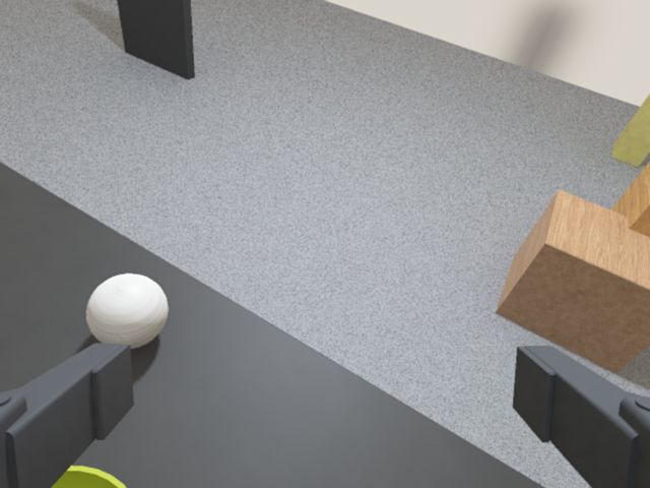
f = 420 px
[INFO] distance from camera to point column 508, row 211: 2171 mm
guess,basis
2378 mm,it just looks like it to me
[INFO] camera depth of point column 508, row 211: 2171 mm
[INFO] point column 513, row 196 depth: 2284 mm
